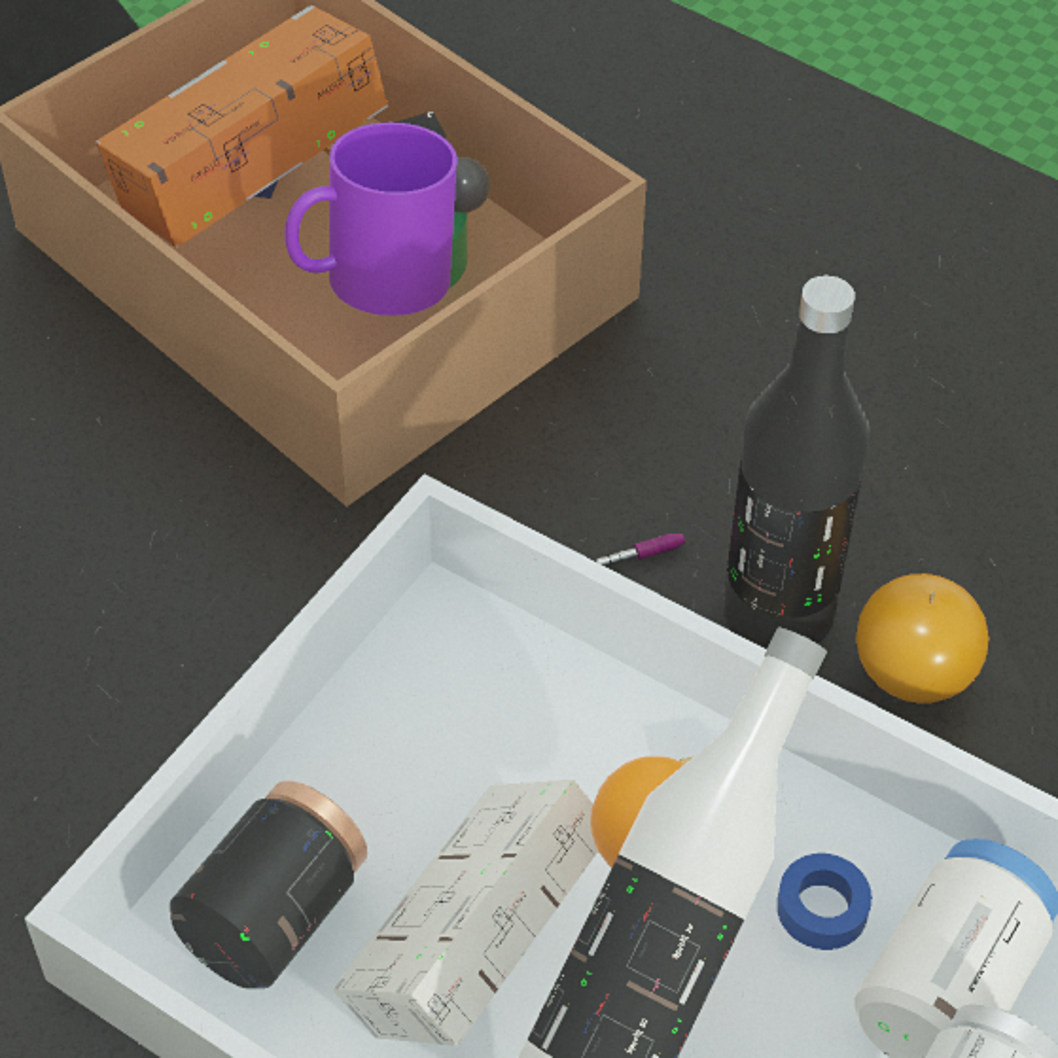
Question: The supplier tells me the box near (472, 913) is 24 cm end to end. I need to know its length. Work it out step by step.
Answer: True size ≈ 24.0 cm (given)
There's nothing to calculate: the length is 24.0 cm.
